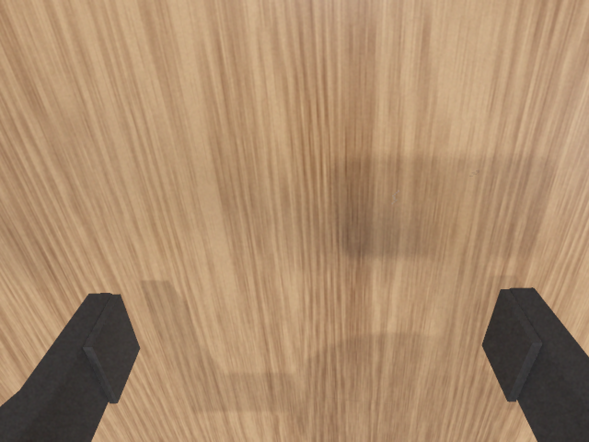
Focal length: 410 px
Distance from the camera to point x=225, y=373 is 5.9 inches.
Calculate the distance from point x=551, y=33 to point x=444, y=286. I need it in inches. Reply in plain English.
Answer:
Straight line: 2.8 inches.
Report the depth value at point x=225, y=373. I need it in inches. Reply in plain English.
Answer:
The stated value is 5.9 inches.
